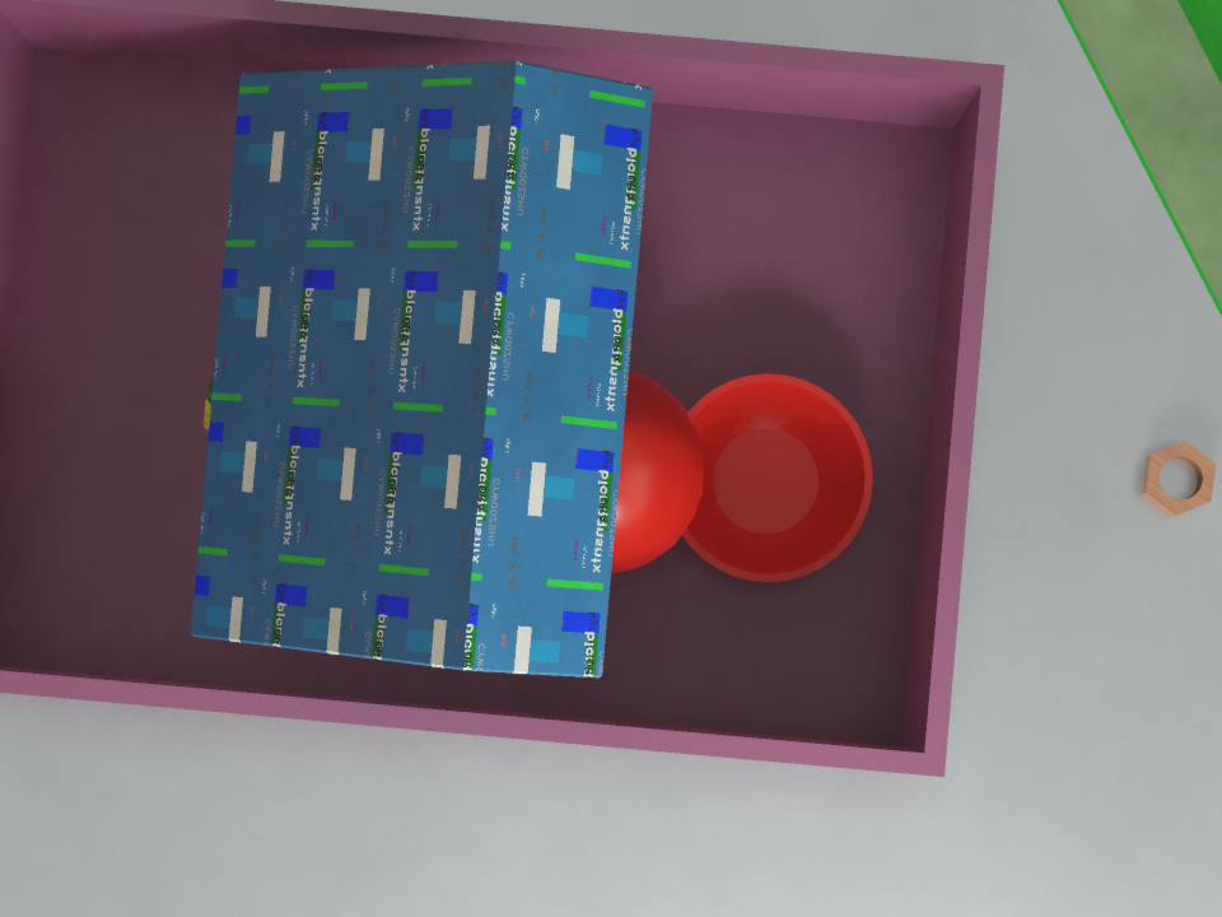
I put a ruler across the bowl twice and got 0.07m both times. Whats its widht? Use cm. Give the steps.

Real size = 7.0 cm, as given
There's nothing to calculate: the width is 7.0 cm.
